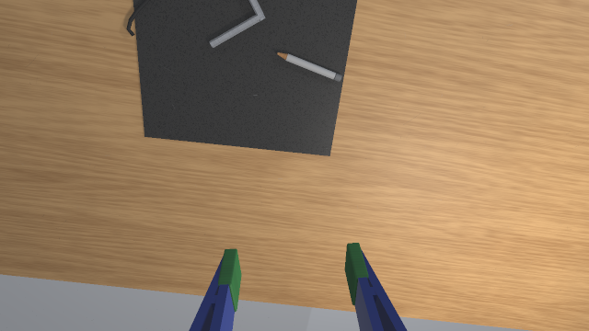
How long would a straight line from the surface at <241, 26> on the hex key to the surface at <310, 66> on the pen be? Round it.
9cm
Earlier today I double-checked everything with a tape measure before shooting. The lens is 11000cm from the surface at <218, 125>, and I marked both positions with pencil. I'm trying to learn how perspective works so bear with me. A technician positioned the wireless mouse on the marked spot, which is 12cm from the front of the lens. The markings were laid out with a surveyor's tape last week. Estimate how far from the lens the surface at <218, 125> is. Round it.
About 42cm, going by the photo. Is 11000cm a typo?
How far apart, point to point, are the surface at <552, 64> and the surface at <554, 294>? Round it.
I'd say 42cm.
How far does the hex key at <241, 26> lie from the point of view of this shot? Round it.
36cm from the camera.
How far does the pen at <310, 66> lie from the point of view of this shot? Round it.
About 38cm from the camera.
